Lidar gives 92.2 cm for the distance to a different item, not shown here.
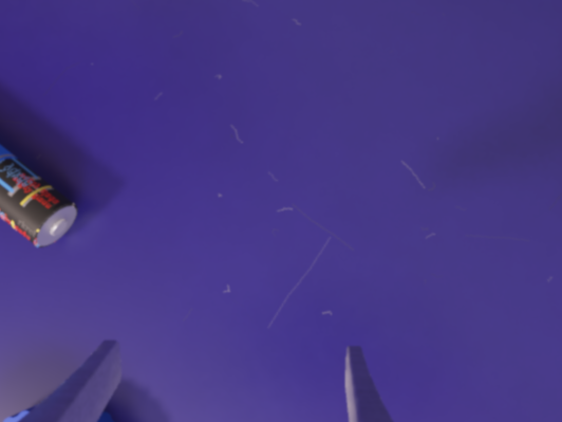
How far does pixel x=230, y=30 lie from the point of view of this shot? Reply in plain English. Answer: Roughly 19.6 cm.
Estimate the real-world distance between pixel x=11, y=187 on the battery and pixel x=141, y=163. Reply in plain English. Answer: Somewhere around 4.2 cm.
